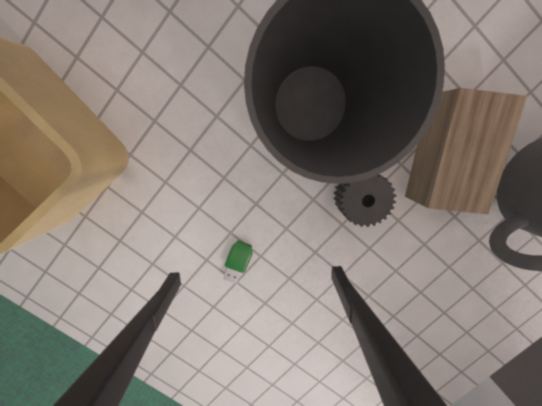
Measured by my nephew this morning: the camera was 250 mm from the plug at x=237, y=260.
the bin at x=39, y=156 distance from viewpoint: 229 mm.
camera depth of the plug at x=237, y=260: 250 mm.
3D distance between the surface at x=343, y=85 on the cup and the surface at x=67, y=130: 197 mm.
